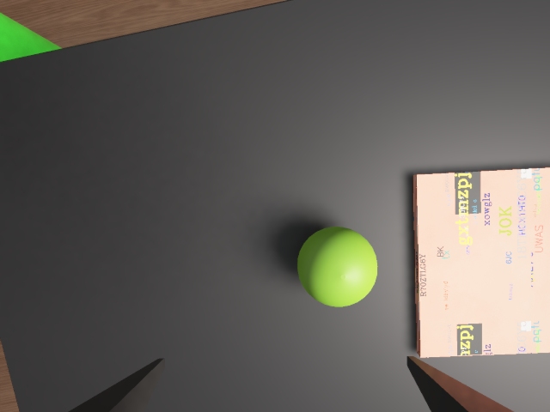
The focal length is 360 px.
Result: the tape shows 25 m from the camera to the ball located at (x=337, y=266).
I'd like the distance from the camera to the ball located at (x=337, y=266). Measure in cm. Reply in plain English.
That 25 m doesn't fit this picture. I'd estimate 24.6 centimetres.

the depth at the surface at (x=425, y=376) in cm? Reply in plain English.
The camera is 13 centimetres from the surface at (x=425, y=376).

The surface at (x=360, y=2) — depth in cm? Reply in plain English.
The depth is 28.8 centimetres.

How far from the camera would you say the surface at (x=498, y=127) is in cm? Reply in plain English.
I'd say 29.3 centimetres.

